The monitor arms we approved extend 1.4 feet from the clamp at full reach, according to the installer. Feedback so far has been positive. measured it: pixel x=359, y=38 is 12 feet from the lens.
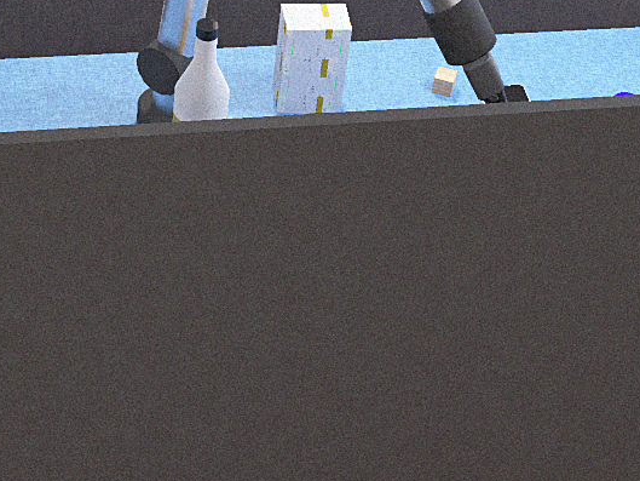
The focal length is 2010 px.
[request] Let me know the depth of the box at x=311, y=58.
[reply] Roughly 10.2 feet
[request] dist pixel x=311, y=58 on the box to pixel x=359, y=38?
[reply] Roughly 1.9 feet
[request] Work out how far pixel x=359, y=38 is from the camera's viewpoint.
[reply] 12 feet
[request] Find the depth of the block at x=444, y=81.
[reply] Roughly 10.6 feet
